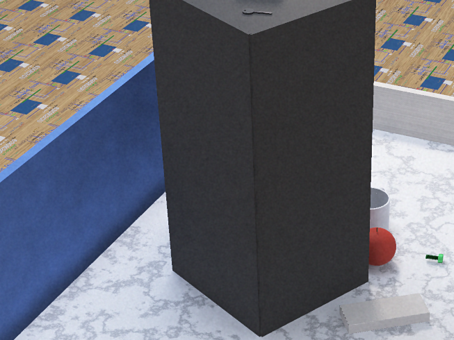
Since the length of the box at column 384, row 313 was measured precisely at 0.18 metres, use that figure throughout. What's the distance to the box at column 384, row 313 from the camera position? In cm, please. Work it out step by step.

Real span = 18.0 cm (your figure)
Opposite edges: (342, 319), (426, 306)
Span in the image = √((426 − 342)² + (319 − 306)²) = 85 px
Focal length ≈ 1200 px
Depth = focal length × real span ÷ span in the image = 1200 × 18.0 ÷ 85 = 254.1 cm
